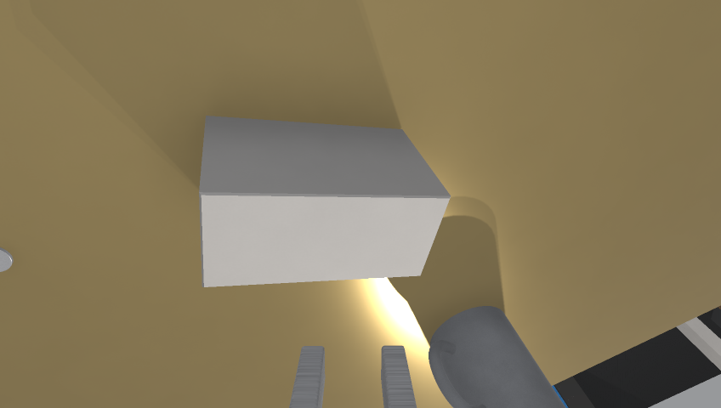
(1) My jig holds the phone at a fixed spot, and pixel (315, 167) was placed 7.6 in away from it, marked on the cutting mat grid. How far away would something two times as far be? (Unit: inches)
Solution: 15.2 in.
